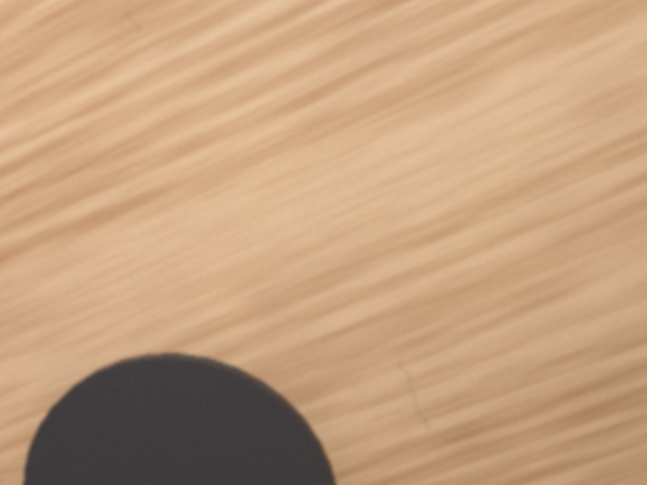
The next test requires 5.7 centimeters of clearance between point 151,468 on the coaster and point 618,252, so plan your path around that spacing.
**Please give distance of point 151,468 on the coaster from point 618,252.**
13.3 centimeters

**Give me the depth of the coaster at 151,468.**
19.2 centimeters

